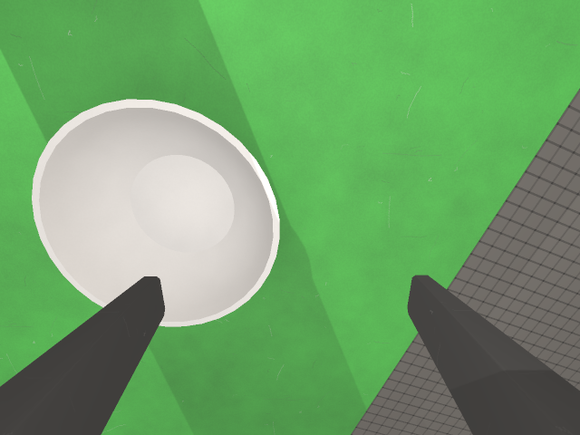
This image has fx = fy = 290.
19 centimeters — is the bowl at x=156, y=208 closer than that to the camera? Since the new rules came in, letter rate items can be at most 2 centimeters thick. yes
